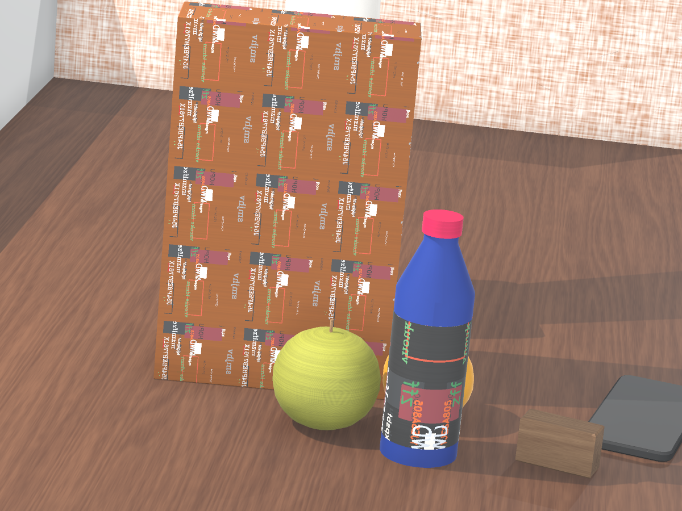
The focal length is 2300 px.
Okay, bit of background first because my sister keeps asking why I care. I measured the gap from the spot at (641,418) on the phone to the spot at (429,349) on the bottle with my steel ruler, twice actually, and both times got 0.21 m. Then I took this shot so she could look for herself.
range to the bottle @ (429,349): 1.53 m
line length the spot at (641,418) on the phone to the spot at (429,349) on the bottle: 0.21 m
